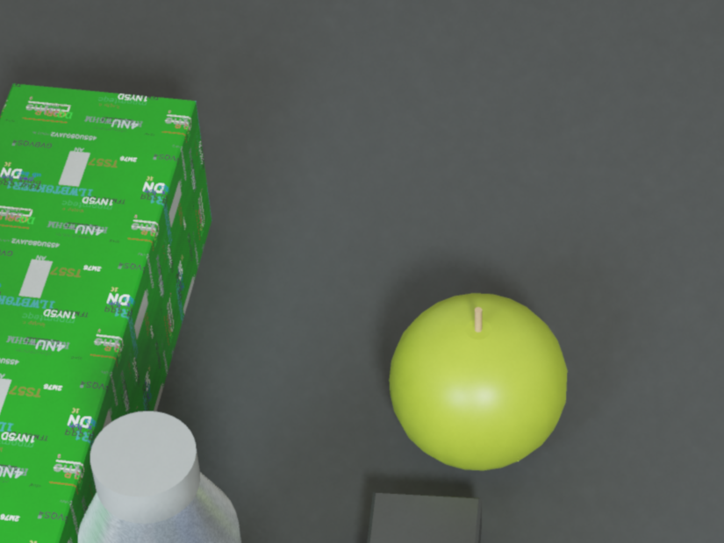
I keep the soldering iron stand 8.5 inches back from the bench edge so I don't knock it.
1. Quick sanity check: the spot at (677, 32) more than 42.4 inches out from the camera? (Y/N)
N
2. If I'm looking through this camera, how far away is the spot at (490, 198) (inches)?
34.6 inches
